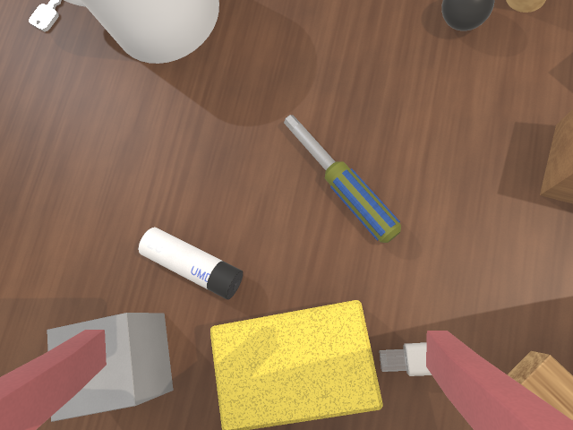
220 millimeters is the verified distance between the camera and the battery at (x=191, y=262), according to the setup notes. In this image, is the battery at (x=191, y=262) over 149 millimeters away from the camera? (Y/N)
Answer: Y
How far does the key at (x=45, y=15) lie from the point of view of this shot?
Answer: 292 millimeters
